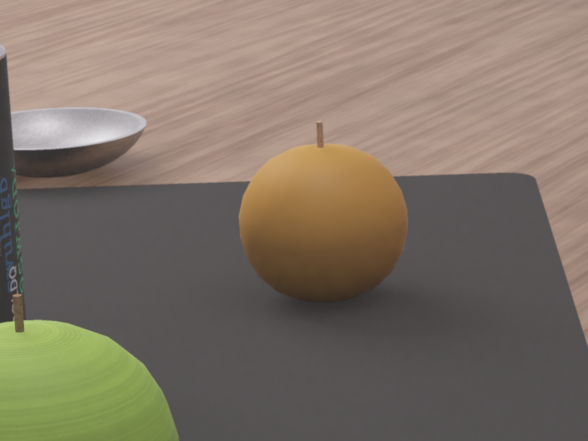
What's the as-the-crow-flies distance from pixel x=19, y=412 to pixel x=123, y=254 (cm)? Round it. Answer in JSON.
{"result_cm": 38}
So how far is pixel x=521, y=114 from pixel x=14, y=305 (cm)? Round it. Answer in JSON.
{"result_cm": 63}
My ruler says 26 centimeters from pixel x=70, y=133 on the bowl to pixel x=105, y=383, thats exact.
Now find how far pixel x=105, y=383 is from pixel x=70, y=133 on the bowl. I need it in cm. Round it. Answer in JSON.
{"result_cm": 26}
